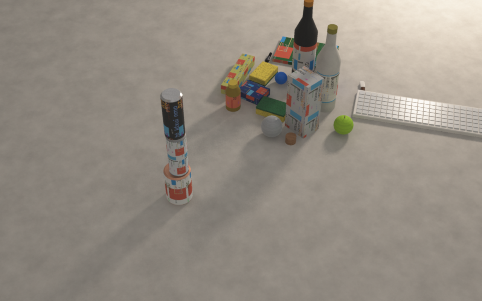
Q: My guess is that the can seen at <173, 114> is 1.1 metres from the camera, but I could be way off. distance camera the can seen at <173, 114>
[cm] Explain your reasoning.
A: Physical size ≈ 5.1 cm
Edges: (162, 115), (183, 113)
Apparent size = √((183 − 162)² + (115 − 113)²) = 21 px
Focal length ≈ 640 px
Depth = focal length × physical size ÷ apparent size = 640 × 5.1 ÷ 21 = 155.4 cm
